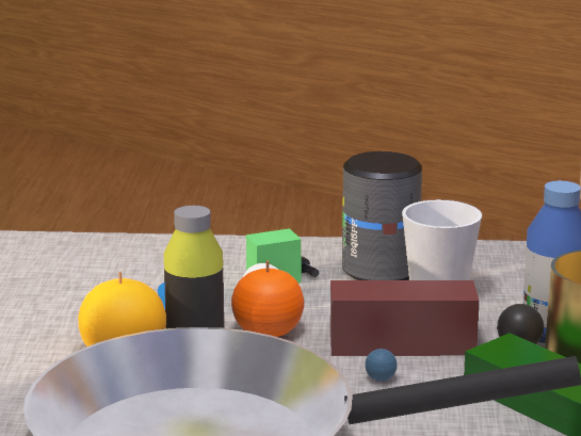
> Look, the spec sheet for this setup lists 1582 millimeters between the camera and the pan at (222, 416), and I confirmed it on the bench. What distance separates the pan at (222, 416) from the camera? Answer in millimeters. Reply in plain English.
The distance from the camera to the pan at (222, 416) is 1582 millimeters.
